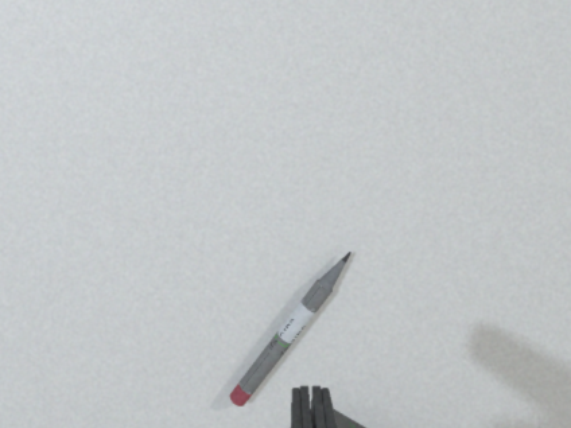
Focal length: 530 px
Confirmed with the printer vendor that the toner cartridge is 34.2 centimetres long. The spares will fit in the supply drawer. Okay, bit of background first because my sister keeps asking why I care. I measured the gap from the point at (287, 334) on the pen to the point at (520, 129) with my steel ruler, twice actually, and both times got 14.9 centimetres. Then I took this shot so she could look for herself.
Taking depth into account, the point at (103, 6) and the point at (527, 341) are 26.6 centimetres apart.
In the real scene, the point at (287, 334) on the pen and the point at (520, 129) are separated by 14.9 centimetres, point to point.
